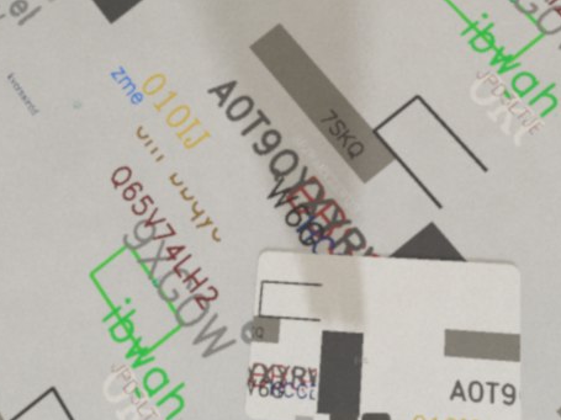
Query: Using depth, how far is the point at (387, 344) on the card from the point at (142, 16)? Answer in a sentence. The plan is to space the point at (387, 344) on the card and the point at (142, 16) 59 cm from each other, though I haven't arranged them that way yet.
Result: I get 15 cm.
